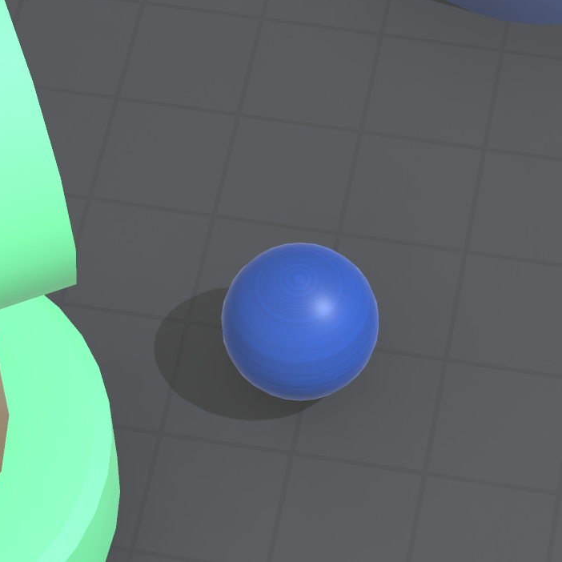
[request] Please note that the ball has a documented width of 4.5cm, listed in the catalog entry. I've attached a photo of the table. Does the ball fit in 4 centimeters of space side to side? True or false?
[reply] False
